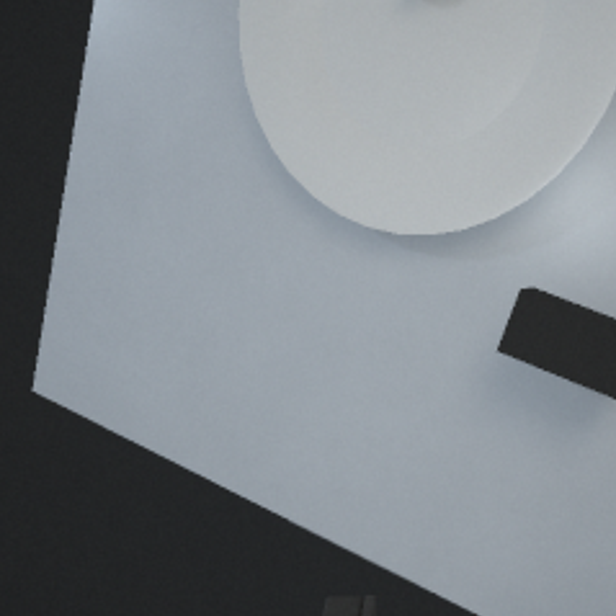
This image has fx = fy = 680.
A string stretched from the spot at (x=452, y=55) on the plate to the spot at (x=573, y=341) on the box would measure 0.18 m.
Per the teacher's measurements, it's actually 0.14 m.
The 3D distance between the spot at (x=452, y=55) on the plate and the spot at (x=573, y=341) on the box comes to 0.14 m.
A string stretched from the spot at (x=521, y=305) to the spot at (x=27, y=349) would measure 1.14 m.
